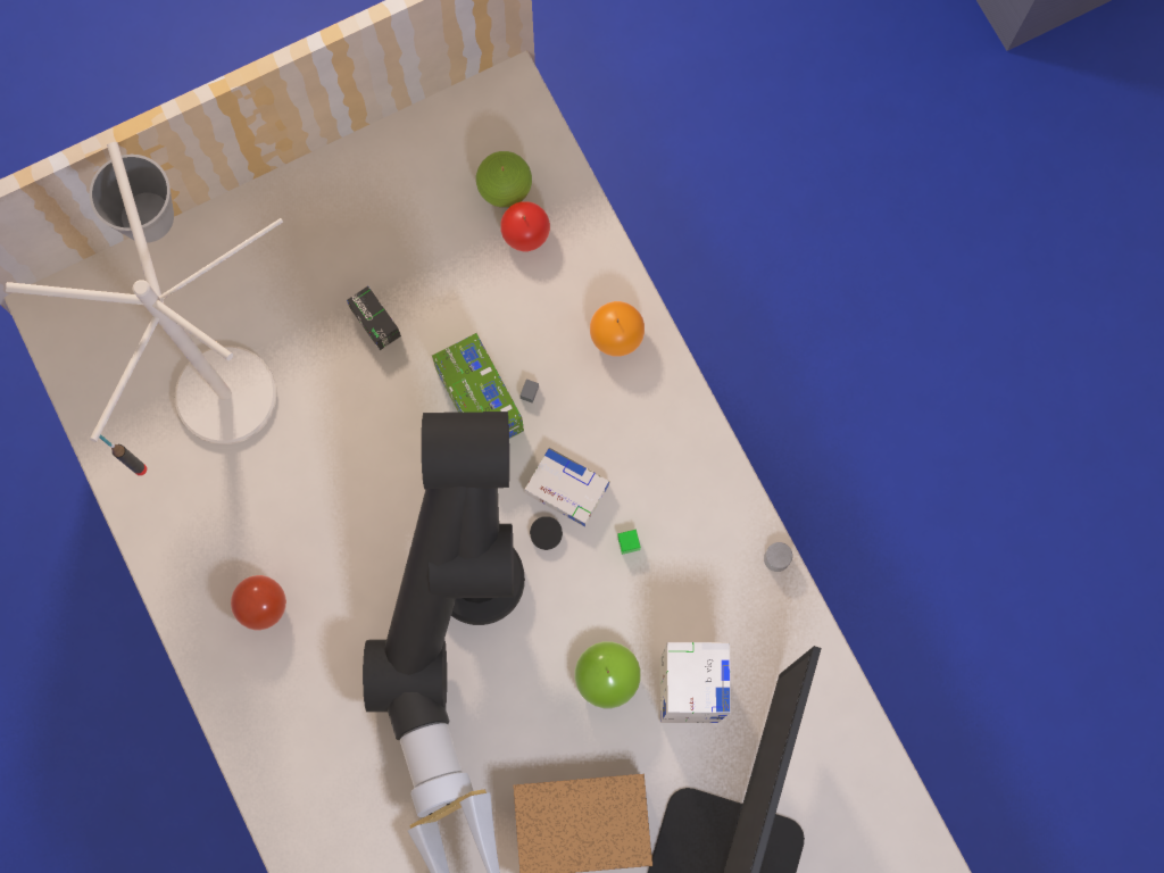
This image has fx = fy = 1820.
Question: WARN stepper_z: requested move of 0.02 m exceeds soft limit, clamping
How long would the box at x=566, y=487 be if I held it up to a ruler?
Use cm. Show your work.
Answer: Distance from the camera: about 226.1 cm
Opposite edges: (535, 469), (597, 503)
Size in pixels = sqrt((597 - 535)^2 + (503 - 469)^2) = 71 px
Actual size = distance from the camera * size in pixels / focal length = 226.1 * 71 / 1820 = 8.8 cm
